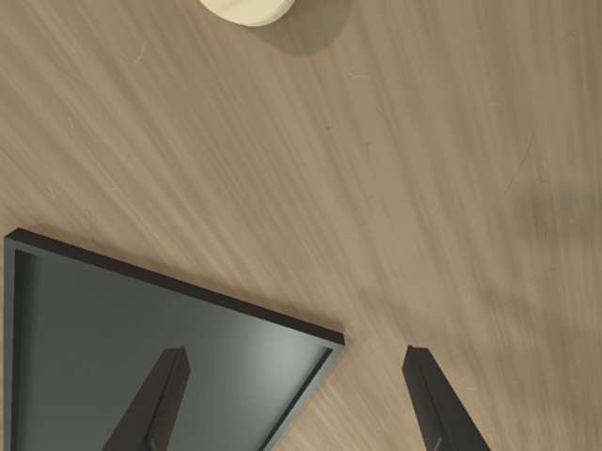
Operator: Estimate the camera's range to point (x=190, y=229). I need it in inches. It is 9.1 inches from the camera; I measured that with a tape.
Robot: It's 9.1 inches.
